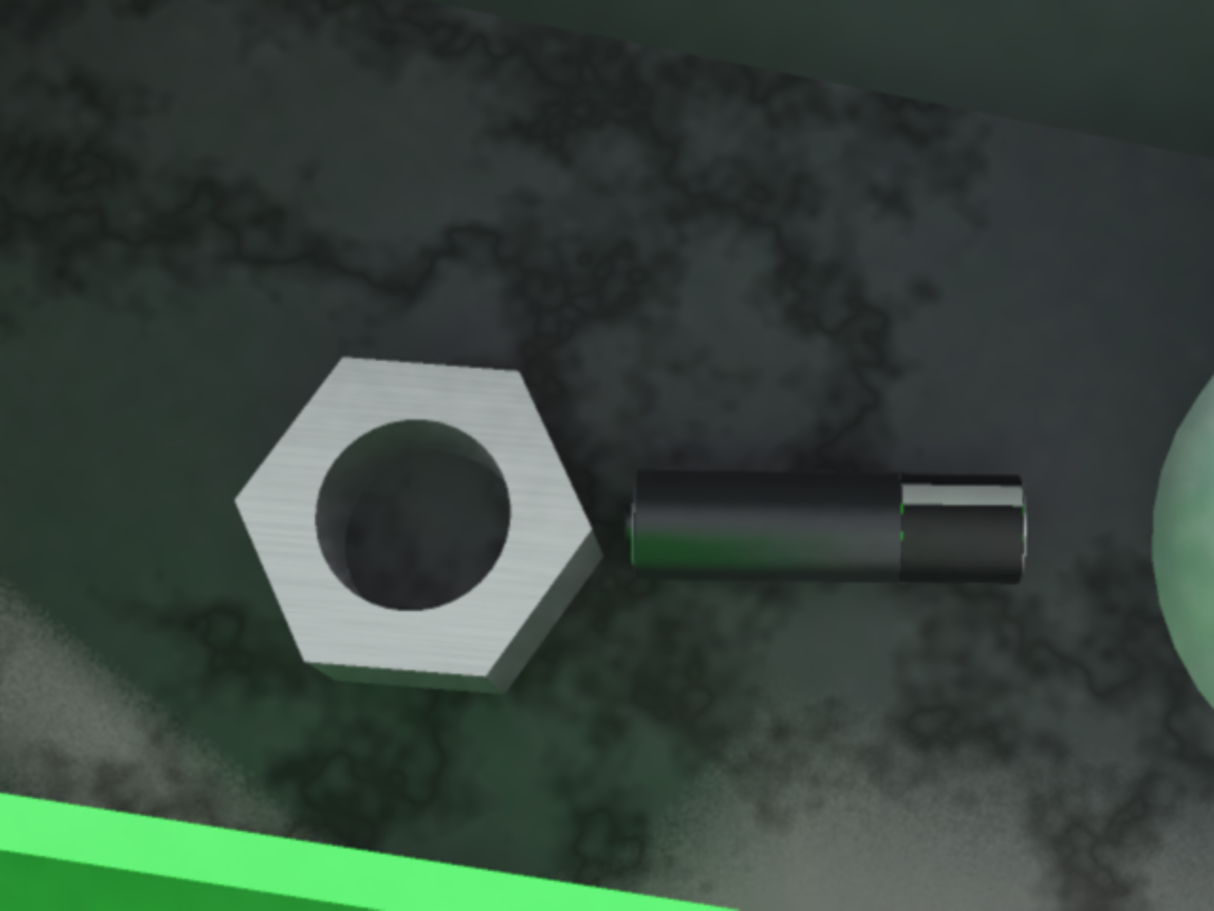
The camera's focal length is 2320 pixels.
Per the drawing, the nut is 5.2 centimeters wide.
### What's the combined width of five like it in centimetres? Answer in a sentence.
Going by the figure you gave, it's 26 cm.

